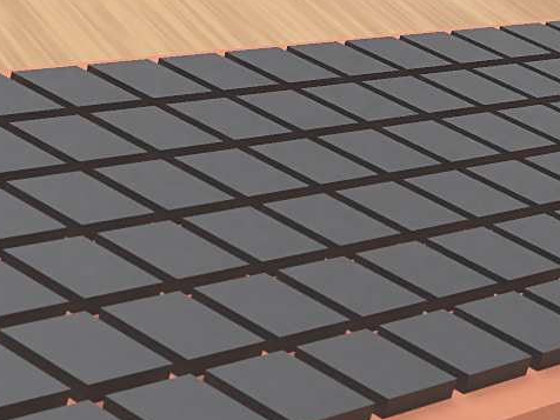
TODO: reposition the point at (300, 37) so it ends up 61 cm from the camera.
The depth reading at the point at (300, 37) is 52.3 cm.
